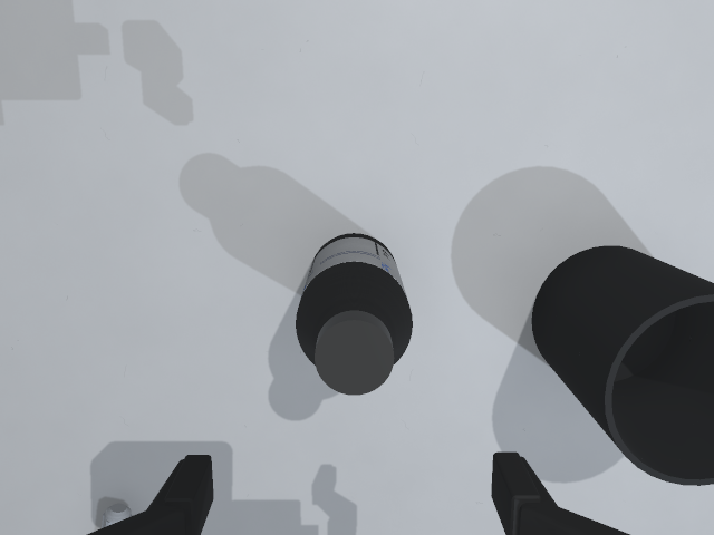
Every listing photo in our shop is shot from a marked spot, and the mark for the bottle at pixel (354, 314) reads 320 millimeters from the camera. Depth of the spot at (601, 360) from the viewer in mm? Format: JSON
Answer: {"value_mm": 364}
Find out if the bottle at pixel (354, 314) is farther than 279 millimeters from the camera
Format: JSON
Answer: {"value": true}
